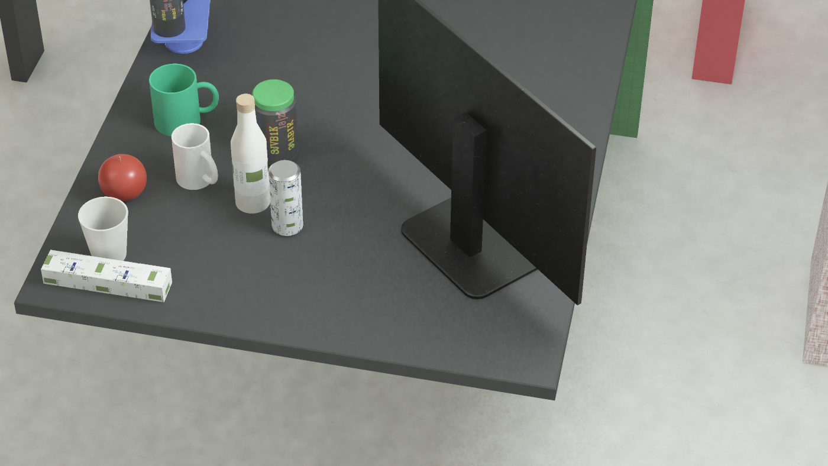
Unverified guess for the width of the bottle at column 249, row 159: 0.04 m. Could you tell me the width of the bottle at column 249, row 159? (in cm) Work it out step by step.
Distance from the camera: about 319.4 cm
Edge pixels: (231, 154), (266, 152)
Apparent size = sqrt((266 - 231)^2 + (154 - 152)^2) = 35 px
Focal length: about 1900 px
True size = distance from the camera * apparent size / focal length = 319.4 * 35 / 1900 = 5.9 cm
